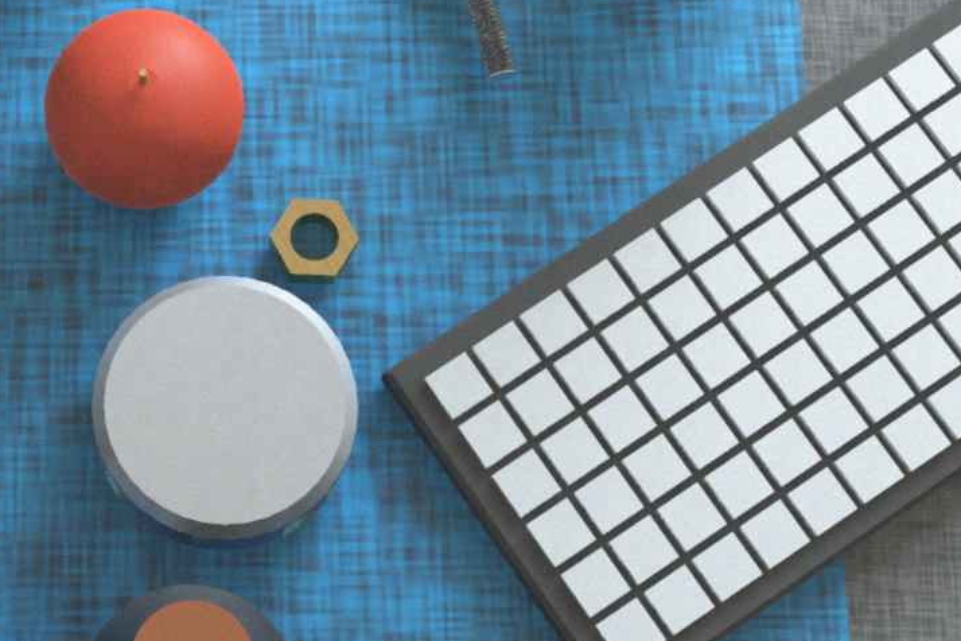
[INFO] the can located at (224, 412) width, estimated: 8.4 cm.
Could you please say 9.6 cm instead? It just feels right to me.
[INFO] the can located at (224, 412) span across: 8.4 cm.
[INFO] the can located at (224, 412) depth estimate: 87.1 cm.
